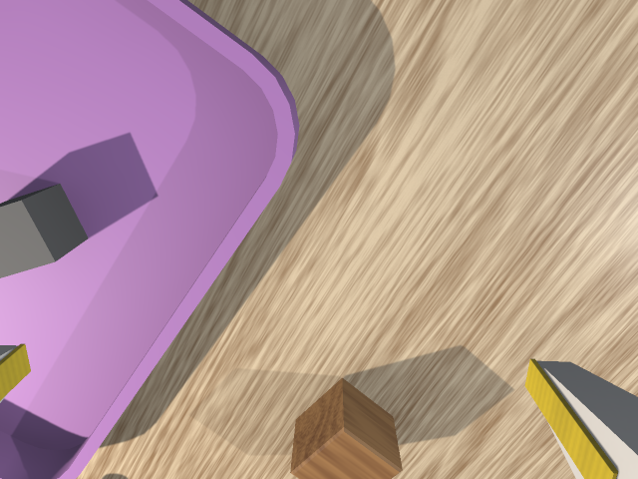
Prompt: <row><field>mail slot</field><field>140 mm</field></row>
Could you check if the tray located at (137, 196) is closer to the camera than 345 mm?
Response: yes

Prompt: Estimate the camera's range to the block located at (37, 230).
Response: 212 mm

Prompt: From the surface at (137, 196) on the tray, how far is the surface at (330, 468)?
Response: 176 mm

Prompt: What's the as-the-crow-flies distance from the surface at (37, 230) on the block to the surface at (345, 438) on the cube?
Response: 181 mm

